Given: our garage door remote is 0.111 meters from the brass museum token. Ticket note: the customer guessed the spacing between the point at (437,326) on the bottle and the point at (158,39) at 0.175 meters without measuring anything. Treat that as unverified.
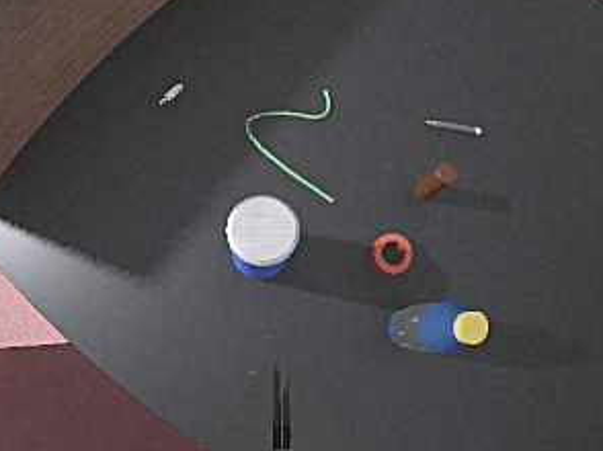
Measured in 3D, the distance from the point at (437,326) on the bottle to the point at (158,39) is 0.553 meters.
